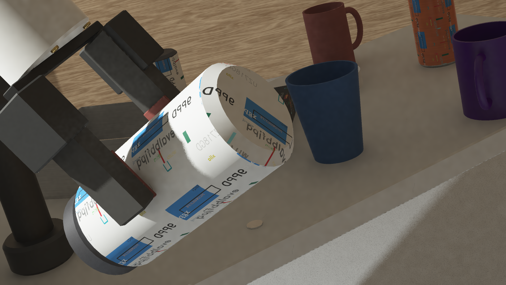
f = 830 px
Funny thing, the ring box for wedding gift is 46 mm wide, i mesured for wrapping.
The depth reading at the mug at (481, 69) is 955 mm.
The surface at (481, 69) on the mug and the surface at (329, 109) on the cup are 181 mm apart.
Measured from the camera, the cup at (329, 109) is 962 mm away.
